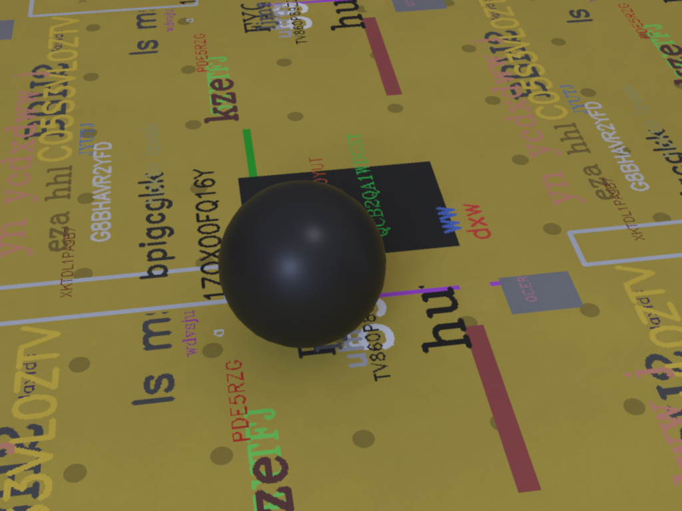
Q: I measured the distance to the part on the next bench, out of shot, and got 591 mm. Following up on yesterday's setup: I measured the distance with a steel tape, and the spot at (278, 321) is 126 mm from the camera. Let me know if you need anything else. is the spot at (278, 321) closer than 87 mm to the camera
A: no
